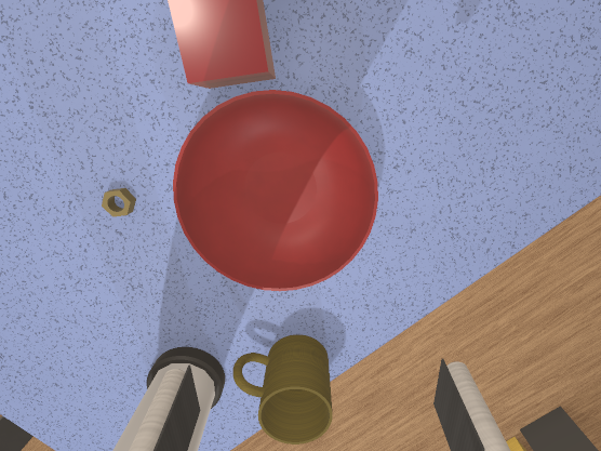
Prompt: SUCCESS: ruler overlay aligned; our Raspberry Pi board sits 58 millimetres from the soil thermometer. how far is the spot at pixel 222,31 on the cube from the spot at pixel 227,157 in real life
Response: 112 millimetres.

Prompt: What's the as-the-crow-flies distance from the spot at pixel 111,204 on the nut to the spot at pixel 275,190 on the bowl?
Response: 167 millimetres.

